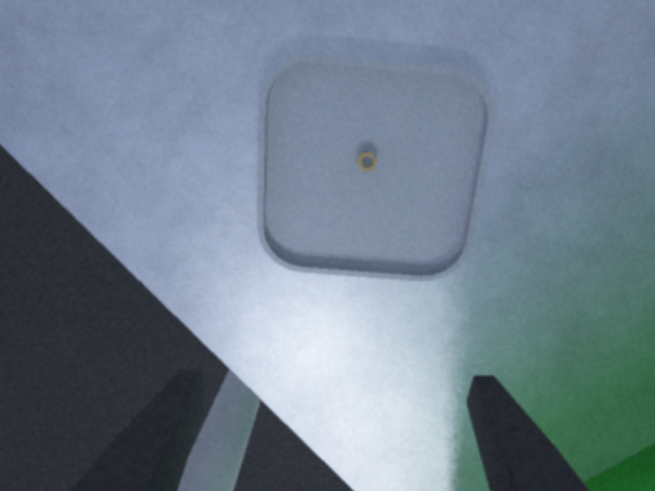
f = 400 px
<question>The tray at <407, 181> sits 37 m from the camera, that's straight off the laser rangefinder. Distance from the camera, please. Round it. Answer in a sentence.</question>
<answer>It looks closer to 37 cm, so I'd double-check that 37 m.</answer>
